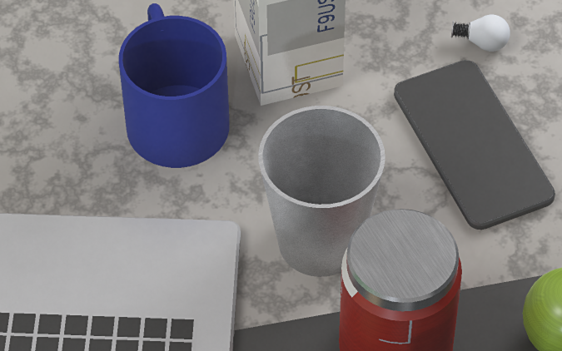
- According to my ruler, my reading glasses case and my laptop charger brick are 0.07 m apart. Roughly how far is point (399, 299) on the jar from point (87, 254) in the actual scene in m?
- 0.27 m
